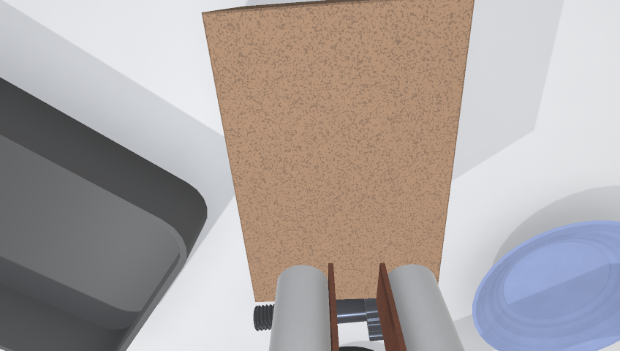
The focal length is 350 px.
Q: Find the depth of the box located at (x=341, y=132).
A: Around 15.1 cm.
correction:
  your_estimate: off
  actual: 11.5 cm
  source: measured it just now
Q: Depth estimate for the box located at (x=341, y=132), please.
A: 11.5 cm.
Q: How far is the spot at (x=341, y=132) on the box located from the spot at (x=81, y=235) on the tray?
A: It comes to 18.6 cm.
